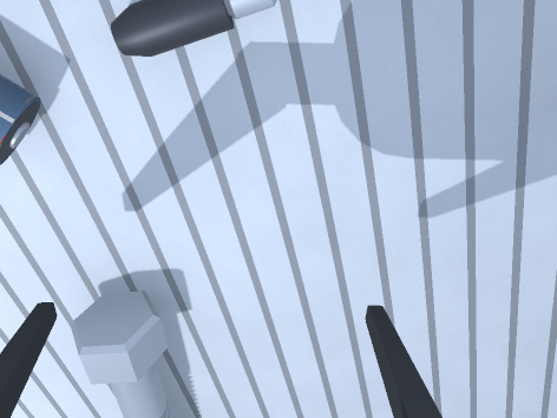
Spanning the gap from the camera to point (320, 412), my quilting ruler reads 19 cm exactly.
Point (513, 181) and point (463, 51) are 4 cm apart.
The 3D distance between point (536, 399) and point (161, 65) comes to 19 cm.
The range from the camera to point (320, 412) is 19 cm.
